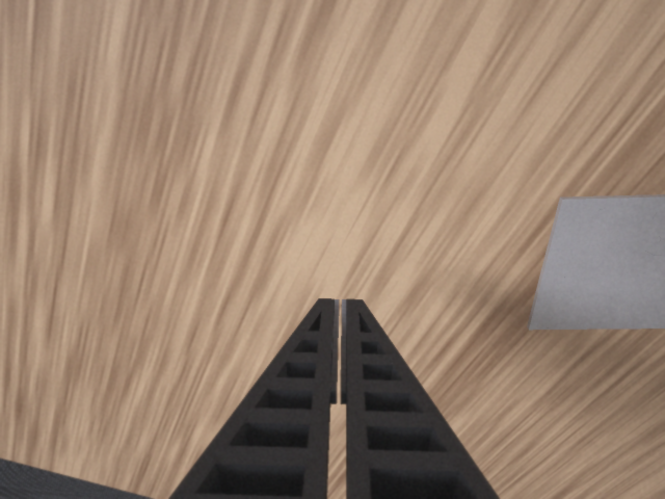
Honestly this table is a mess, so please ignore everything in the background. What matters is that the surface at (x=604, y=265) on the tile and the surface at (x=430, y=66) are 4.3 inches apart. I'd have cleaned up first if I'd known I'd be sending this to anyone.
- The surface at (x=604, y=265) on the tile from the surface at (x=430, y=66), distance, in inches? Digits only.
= 4.3
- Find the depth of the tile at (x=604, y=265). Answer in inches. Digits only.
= 6.7
